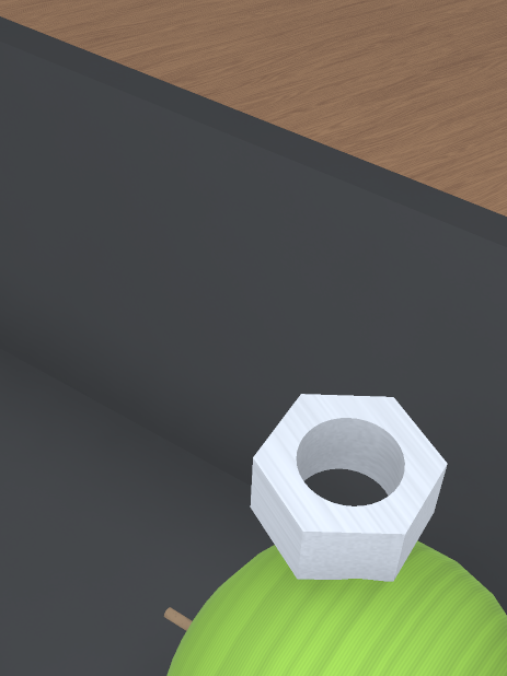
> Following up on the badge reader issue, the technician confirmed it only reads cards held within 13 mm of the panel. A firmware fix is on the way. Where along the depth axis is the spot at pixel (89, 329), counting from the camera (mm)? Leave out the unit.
337
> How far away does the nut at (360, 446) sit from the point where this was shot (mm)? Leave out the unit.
220
